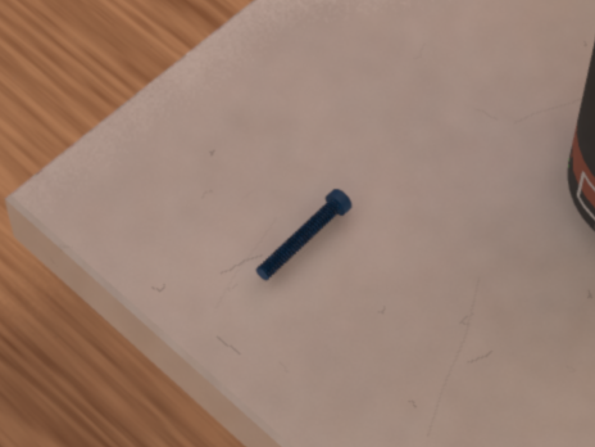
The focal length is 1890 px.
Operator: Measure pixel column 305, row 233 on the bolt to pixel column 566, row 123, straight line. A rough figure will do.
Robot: As the crow flies, pixel column 305, row 233 on the bolt to pixel column 566, row 123 is 11 cm.
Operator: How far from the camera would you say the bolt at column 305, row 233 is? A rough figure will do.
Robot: The range from the camera to the bolt at column 305, row 233 is 66 cm.
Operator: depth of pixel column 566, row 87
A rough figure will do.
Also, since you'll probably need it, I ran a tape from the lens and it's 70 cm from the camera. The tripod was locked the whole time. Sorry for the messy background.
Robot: Seen from the camera, pixel column 566, row 87 lies at a depth of 70 cm.
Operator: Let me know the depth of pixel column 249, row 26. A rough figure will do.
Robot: Seen from the camera, pixel column 249, row 26 lies at a depth of 72 cm.
